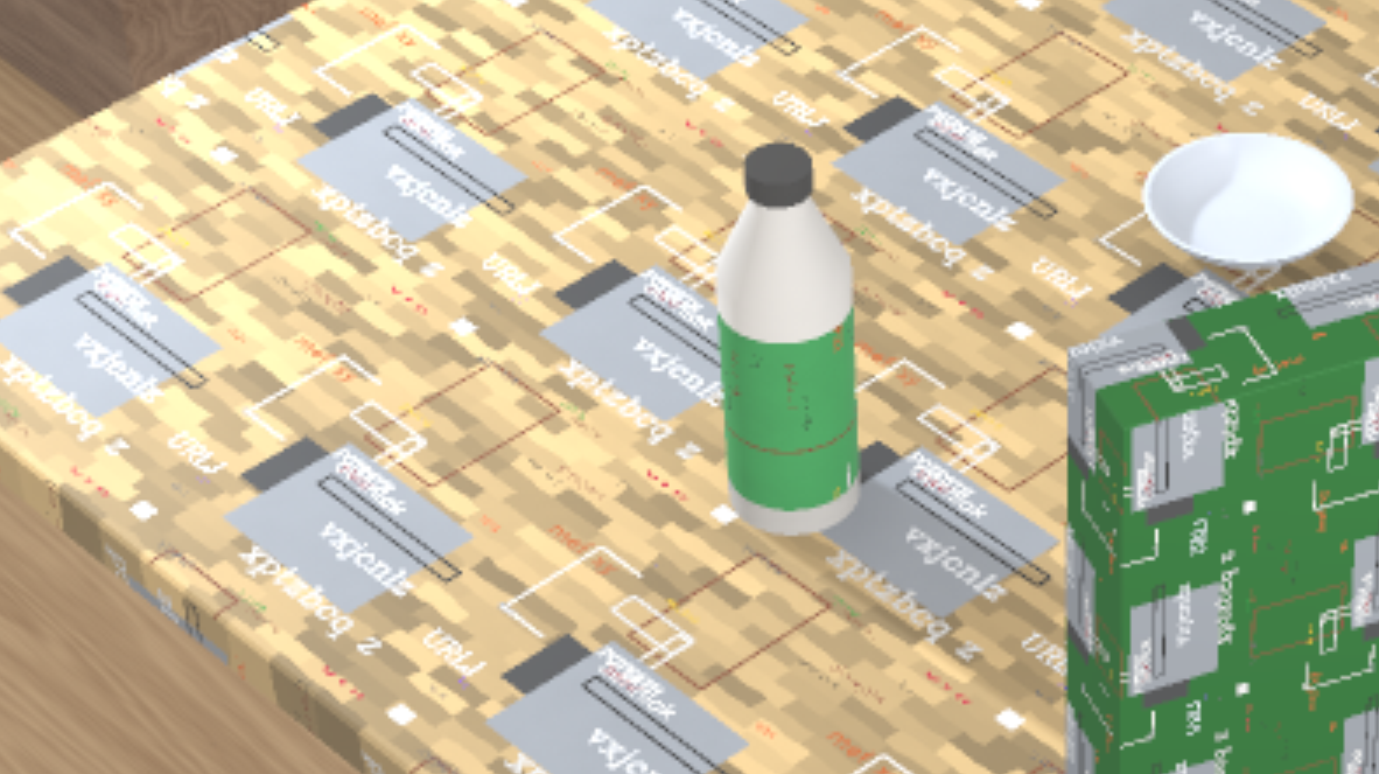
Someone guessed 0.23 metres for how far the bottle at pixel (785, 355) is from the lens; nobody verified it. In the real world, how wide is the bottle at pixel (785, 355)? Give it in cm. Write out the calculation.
Depth ≈ 213.1 cm
Endpoints: (722, 343), (852, 335)
Apparent span = √((852 - 722)² + (343 - 335)²) = 130 px
Focal length ≈ 4820 px
Actual span = depth × apparent span / focal length = 213.1 × 130 / 4820 = 5.7 cm
